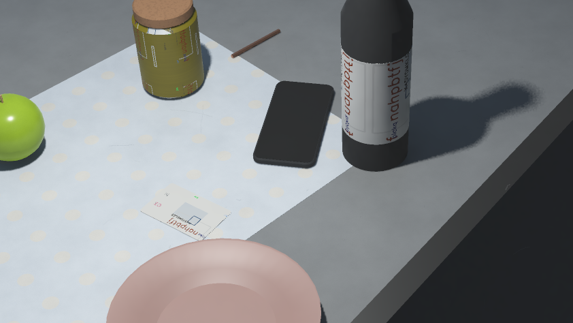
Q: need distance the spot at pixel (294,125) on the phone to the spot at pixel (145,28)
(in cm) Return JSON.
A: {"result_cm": 20.6}
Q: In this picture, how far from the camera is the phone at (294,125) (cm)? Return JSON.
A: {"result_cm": 127.1}
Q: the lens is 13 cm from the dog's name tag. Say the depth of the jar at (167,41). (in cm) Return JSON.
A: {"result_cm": 127}
